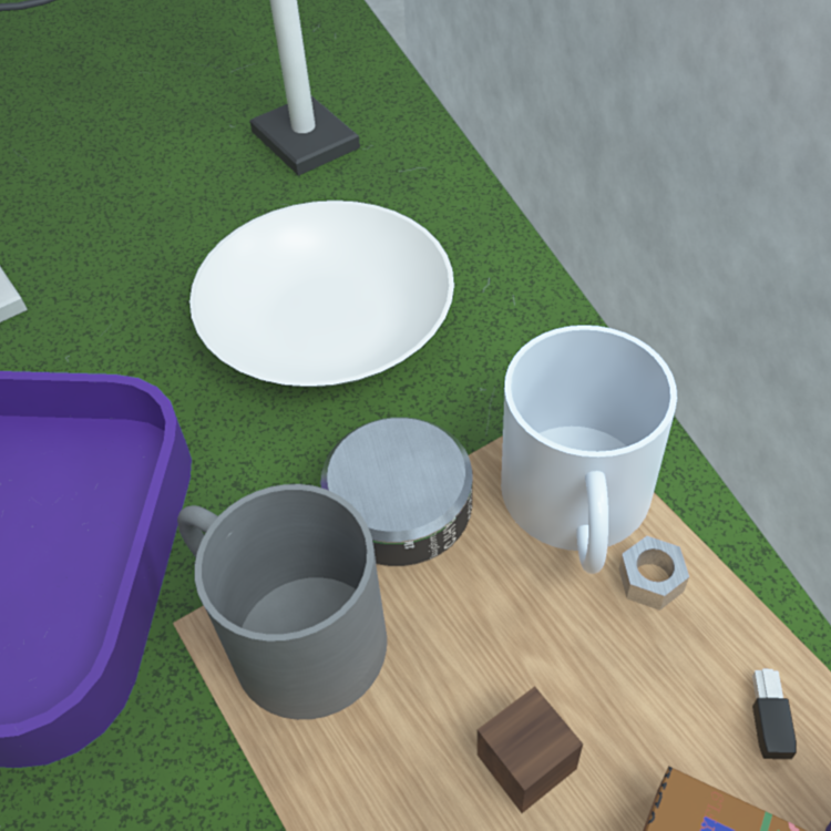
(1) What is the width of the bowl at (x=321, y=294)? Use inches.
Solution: 6.8 in.
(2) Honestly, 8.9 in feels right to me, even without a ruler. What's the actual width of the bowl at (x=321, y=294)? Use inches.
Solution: 6.8 in.
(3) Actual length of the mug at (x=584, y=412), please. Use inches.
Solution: 4.9 in.
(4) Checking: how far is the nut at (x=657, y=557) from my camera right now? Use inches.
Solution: 21 in.
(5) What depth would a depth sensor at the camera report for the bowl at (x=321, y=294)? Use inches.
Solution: 26.6 in.
